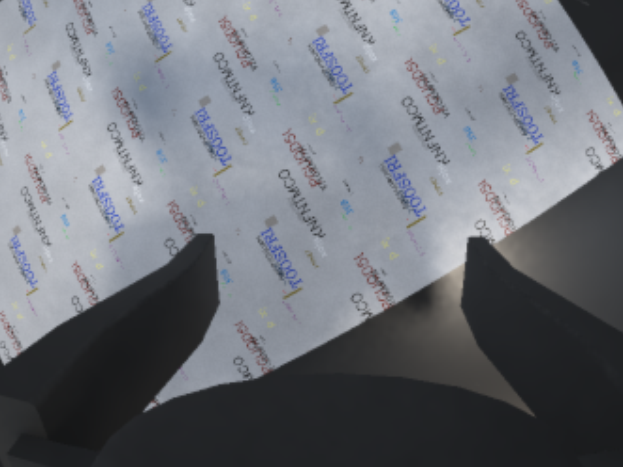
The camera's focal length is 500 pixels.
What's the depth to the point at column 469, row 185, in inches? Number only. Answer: 7.1
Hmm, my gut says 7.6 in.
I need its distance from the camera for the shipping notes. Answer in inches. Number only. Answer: 7.1
